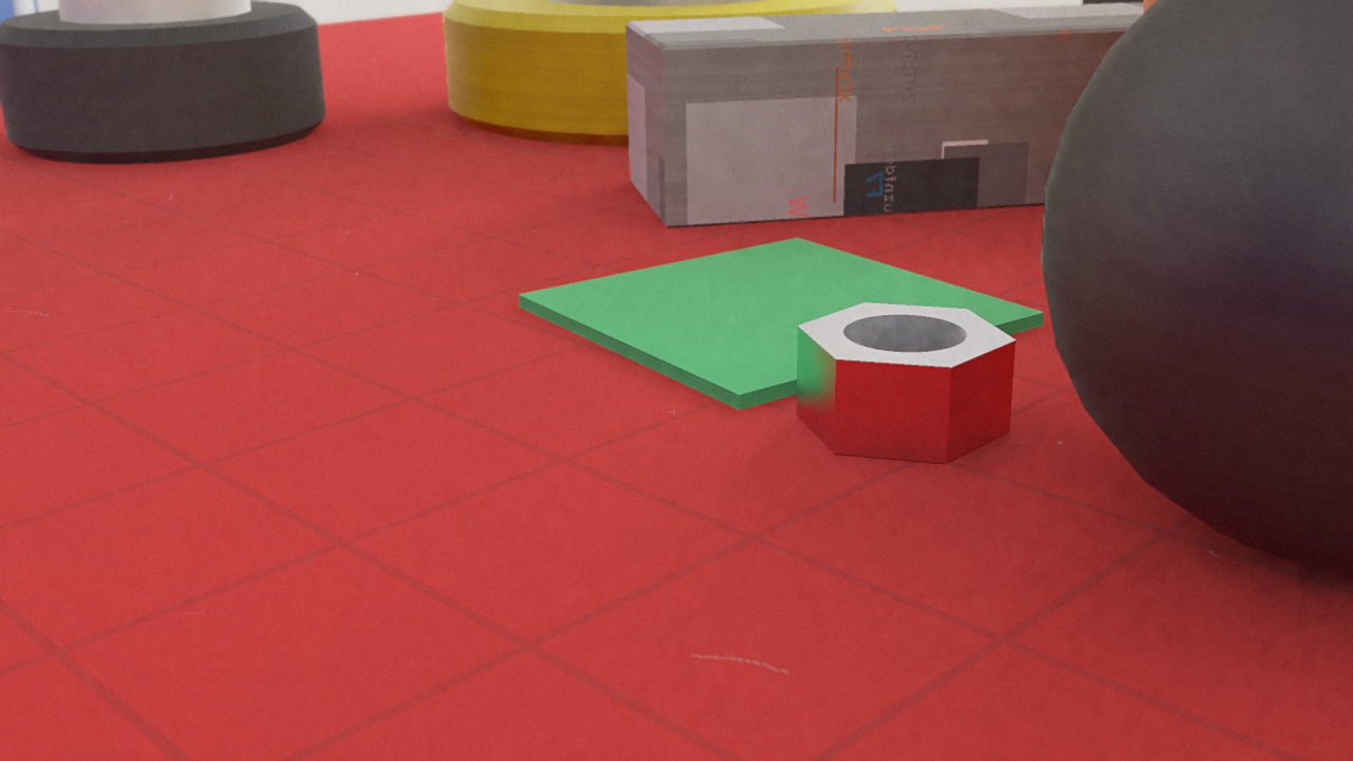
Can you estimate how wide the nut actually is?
2.9 cm, roughly.
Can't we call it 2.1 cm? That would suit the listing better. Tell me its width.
That'd be about 2.9 cm.
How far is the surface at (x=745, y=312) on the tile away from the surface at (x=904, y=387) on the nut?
roughly 6.2 cm
